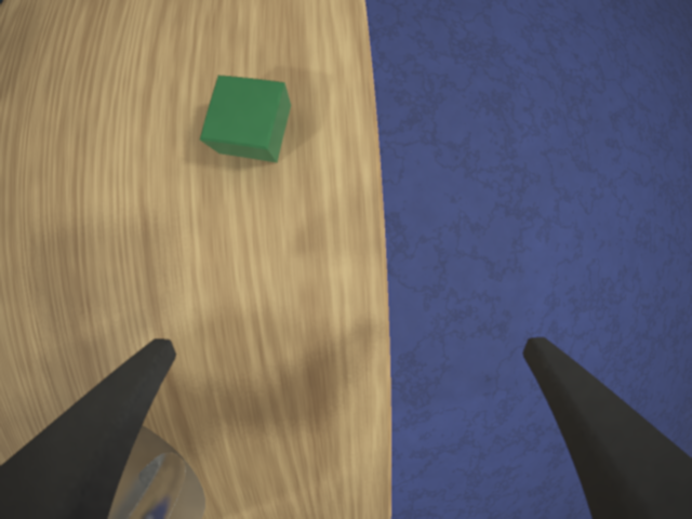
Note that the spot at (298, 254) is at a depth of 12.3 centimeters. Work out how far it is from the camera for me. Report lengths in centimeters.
12.3 cm from the camera.
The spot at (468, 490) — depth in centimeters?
The depth is 92.5 cm.
